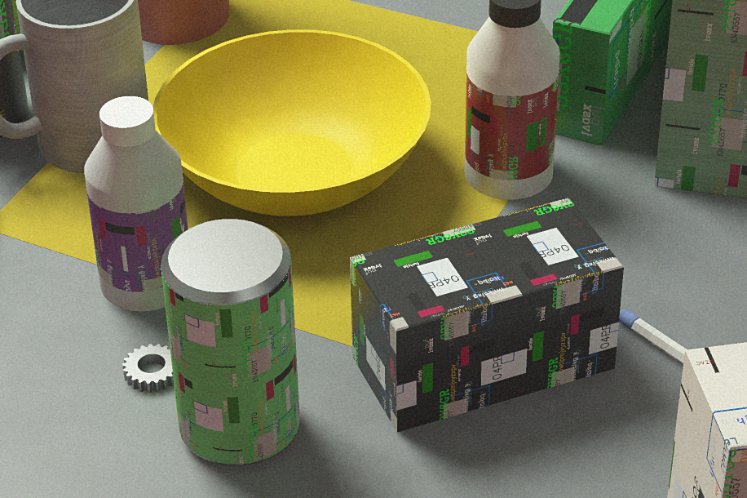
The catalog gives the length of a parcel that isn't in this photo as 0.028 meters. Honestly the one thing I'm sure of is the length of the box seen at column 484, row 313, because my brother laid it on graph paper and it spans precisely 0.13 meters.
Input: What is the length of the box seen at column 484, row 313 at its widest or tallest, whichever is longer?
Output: 0.13 meters
